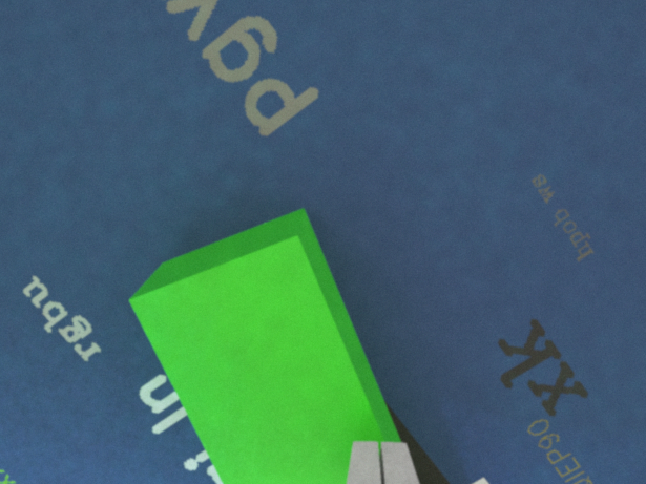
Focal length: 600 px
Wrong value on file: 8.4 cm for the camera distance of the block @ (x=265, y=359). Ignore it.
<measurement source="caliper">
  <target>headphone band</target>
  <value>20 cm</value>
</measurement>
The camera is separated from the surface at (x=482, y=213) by 12.9 cm.
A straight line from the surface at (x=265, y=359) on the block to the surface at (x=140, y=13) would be 7.3 cm long.
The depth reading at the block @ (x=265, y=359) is 11.3 cm.
